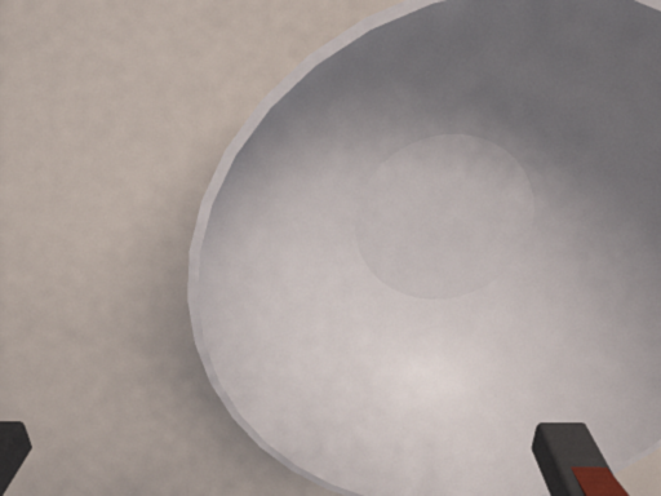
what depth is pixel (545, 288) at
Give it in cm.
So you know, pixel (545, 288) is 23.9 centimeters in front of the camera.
23.9 centimetres
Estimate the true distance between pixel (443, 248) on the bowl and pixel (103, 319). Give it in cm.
15.6 centimetres
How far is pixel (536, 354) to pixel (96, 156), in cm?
20.2 centimetres
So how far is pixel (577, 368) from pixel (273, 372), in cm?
12.8 centimetres
